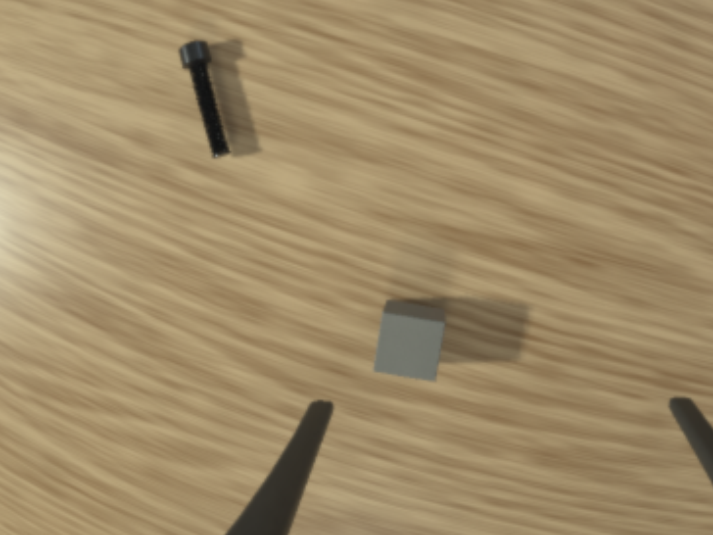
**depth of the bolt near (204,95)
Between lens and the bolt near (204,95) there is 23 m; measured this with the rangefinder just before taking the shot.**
Roughly 22.9 centimeters. The 23 m figure must have the wrong number or unit.

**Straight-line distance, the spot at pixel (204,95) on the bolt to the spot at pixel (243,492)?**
16.9 centimeters

